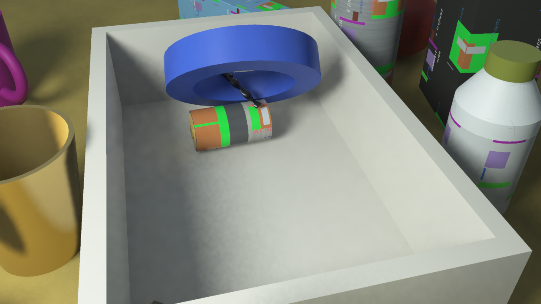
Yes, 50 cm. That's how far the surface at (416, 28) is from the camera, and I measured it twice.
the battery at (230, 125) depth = 39.2 cm
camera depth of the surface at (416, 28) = 50 cm
